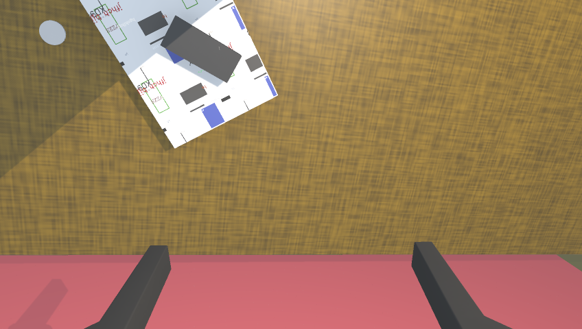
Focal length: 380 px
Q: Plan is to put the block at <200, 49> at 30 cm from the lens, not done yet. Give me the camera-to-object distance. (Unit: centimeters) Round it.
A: 35 cm
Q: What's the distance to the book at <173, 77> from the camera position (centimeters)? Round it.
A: 38 cm
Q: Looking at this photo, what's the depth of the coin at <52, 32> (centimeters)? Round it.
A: 36 cm
